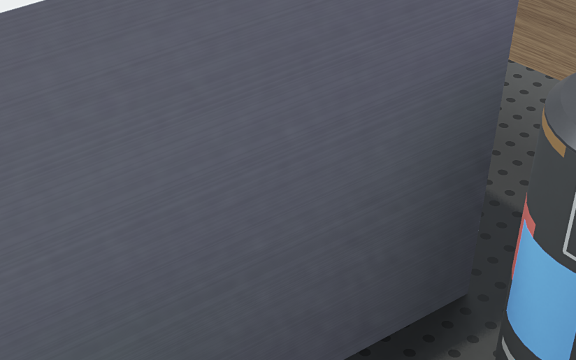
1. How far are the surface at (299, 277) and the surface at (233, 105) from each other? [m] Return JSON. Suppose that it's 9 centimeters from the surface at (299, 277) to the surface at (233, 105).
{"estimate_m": 0.09}
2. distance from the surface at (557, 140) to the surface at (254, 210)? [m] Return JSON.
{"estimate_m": 0.104}
